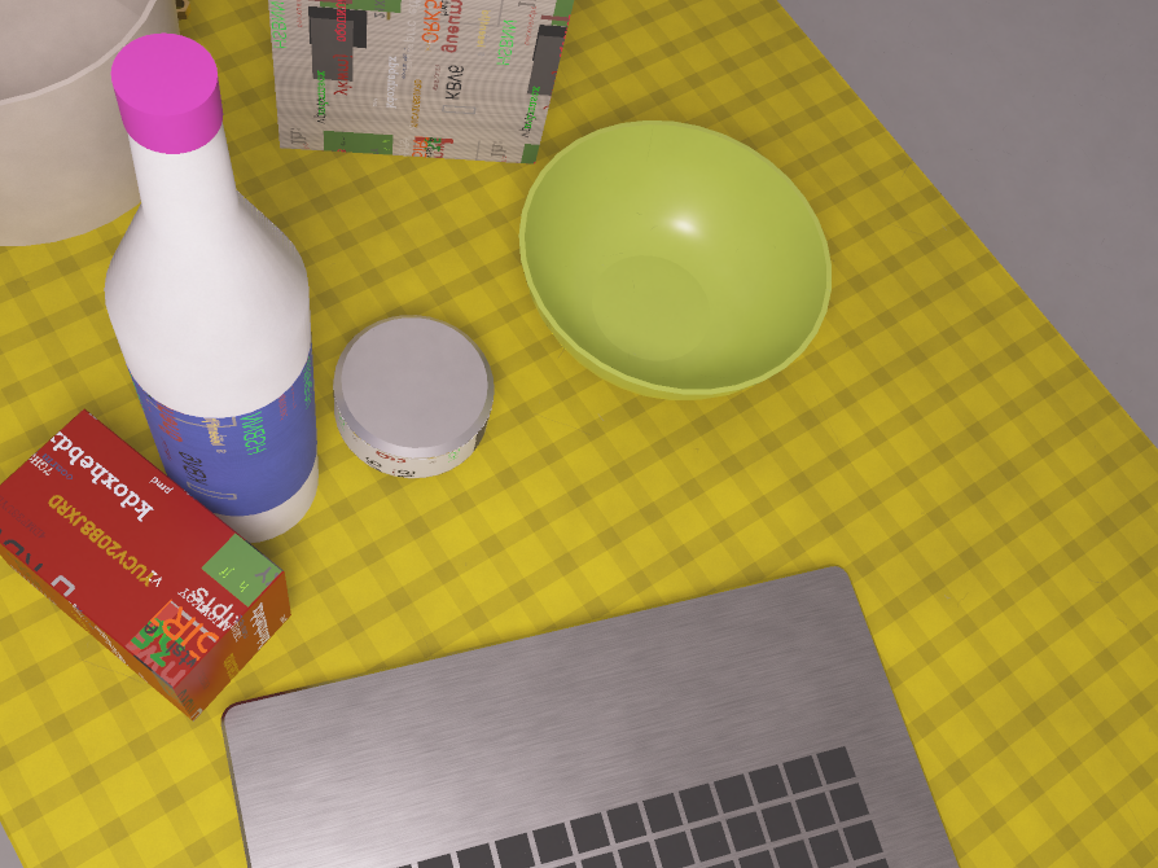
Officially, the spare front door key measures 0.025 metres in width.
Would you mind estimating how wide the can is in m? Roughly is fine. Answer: 0.08 metres wide.
